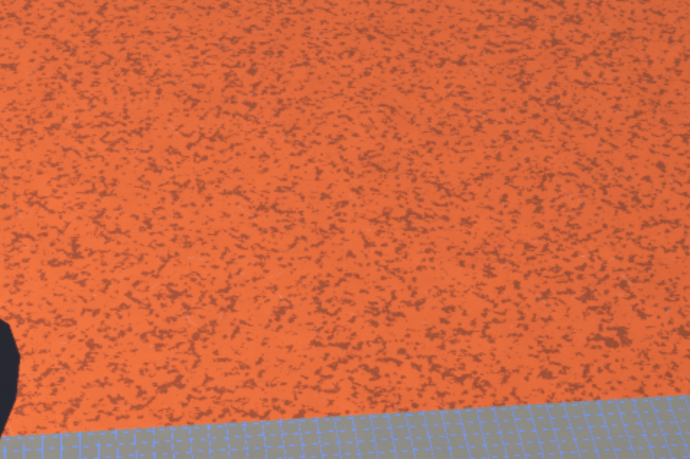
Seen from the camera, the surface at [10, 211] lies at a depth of 246.7 cm.
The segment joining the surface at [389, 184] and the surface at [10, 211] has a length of 45 cm.
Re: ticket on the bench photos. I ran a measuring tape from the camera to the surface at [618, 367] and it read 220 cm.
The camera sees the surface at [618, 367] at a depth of 220 cm.
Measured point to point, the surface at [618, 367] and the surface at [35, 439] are 116.5 cm apart.
